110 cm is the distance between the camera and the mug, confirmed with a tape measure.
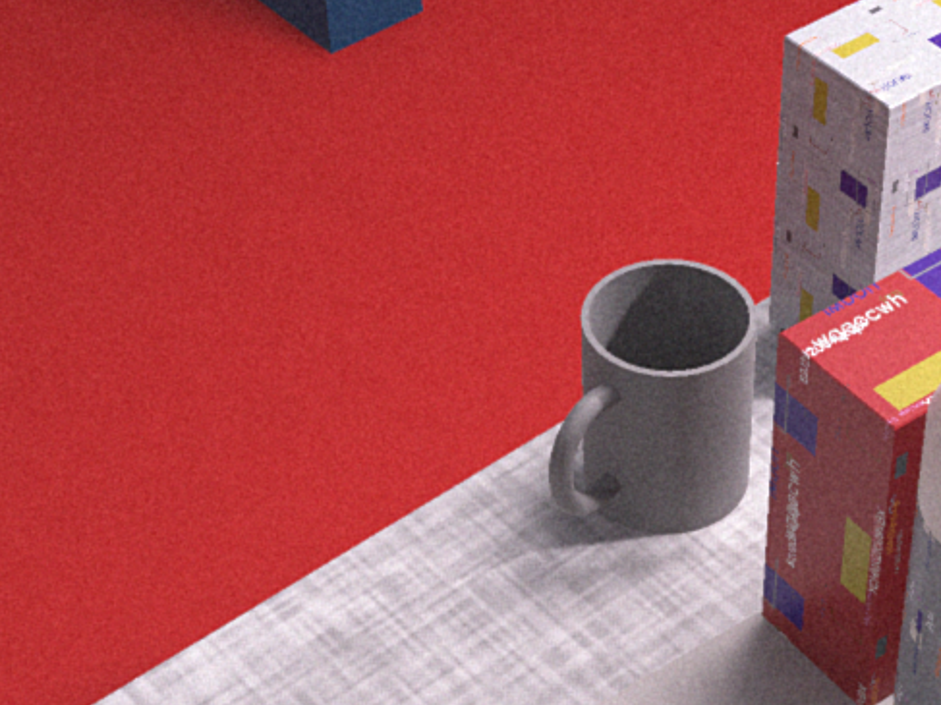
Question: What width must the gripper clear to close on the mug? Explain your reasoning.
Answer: Distance from the camera = 110.0 cm (your figure)
Edges: (583, 378), (751, 414)
Size in the image = √((751 − 583)² + (414 − 378)²) = 172 px
Focal length ≈ 2400 px
Real size = distance from the camera × size in the image / focal length = 110.0 × 172 / 2400 = 7.9 cm
